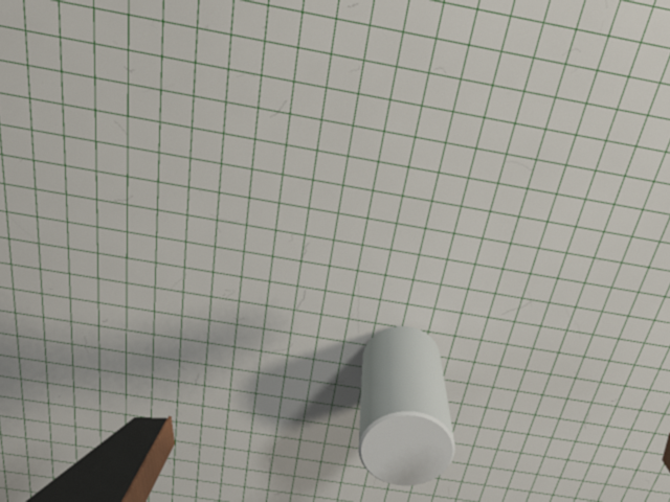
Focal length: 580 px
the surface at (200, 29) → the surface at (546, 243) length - 15.6 centimeters.
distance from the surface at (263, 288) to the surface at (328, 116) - 7.9 centimeters.
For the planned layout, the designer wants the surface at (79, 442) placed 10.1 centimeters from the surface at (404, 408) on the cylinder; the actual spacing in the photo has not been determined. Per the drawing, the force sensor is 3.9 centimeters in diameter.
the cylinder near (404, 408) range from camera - 20.2 centimeters.
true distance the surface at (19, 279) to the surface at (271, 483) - 15.3 centimeters.
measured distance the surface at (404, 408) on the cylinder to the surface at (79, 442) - 17.9 centimeters.
